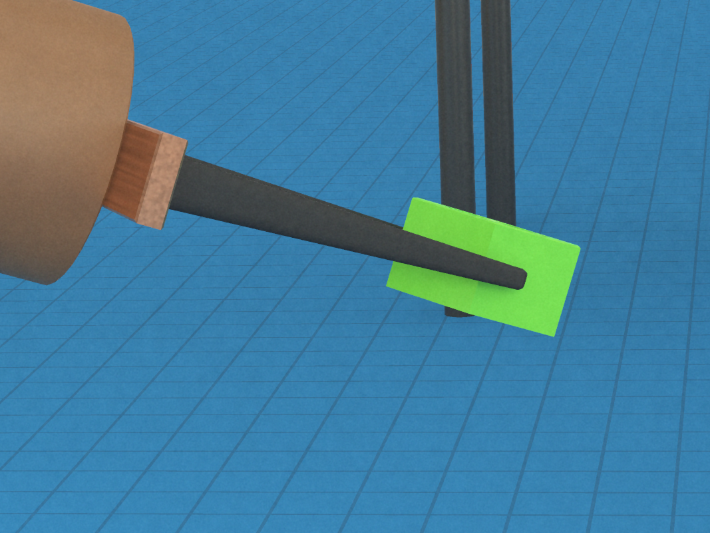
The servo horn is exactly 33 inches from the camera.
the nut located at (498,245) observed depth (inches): 23.2
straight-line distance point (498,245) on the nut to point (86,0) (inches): 177.3
